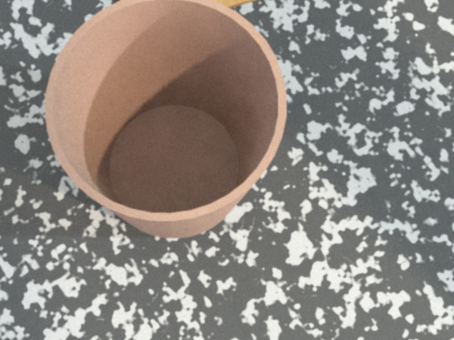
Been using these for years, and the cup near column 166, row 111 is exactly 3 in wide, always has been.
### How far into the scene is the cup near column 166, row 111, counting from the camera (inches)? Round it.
18 in

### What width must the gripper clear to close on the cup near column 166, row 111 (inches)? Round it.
3 in

